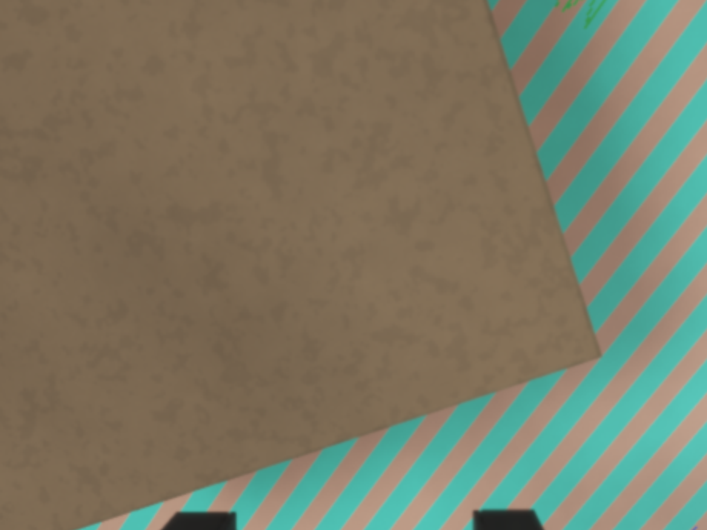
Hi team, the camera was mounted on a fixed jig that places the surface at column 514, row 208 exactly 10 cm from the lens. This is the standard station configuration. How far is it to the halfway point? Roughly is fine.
5 cm
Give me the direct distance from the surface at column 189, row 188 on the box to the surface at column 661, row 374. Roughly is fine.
10 cm
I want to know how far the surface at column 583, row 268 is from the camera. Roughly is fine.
15 cm
